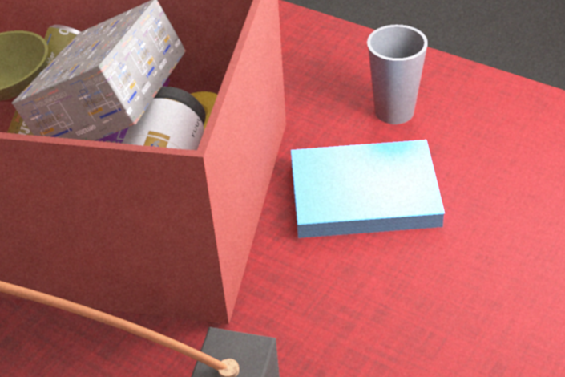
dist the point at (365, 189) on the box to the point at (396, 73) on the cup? 14.2 cm
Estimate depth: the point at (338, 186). 99.6 cm
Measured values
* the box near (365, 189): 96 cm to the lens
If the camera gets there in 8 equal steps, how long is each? 12 cm
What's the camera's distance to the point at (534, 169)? 99.9 cm
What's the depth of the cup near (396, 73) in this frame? 100.4 cm
